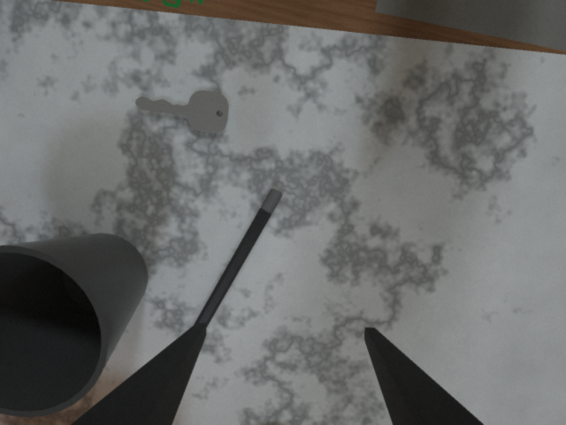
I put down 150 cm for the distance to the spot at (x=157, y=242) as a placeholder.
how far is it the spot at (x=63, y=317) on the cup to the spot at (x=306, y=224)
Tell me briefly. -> ~16.1 cm
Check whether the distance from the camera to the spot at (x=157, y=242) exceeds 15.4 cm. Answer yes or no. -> Yes.
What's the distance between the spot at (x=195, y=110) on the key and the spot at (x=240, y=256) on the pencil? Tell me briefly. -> It comes to 9.3 cm.
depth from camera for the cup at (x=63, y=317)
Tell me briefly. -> Looks like 22.6 cm.
